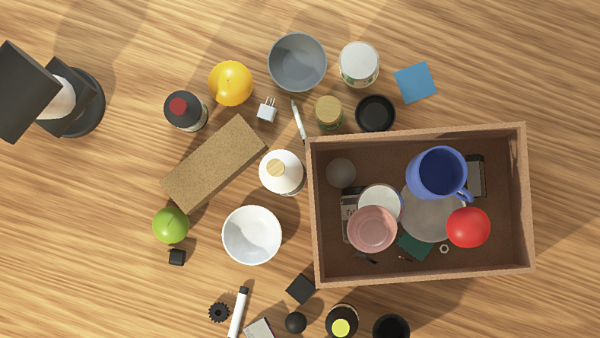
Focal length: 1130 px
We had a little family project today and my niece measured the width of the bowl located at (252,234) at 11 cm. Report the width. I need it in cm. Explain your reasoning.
Real span ~ 11.0 cm (given)
Answer: 11.0 cm
